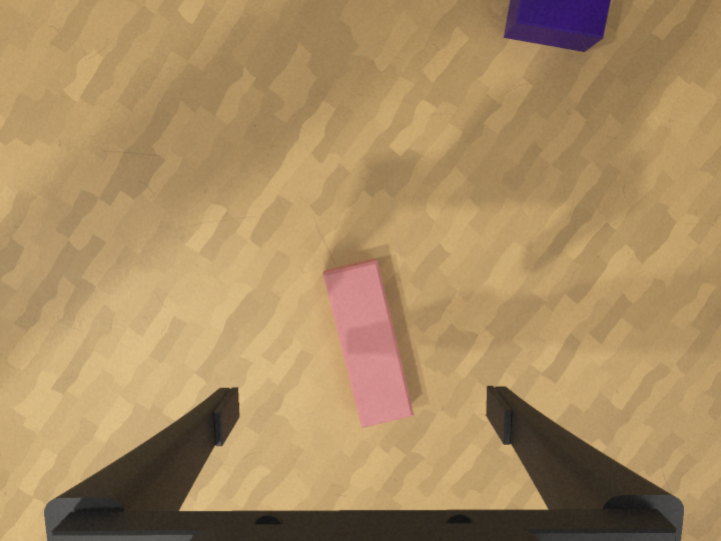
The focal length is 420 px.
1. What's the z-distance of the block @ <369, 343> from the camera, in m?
0.207 meters
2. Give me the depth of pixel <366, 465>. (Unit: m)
0.229 meters
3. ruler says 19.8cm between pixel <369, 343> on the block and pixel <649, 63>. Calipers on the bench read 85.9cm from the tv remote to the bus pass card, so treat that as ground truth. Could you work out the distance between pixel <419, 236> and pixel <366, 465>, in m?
0.127 meters
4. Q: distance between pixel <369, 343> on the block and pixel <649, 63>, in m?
0.198 meters
